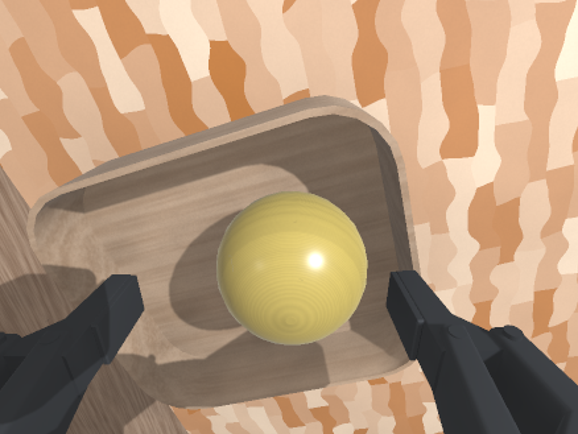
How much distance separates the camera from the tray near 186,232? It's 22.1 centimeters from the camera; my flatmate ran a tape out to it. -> 22.1 centimeters
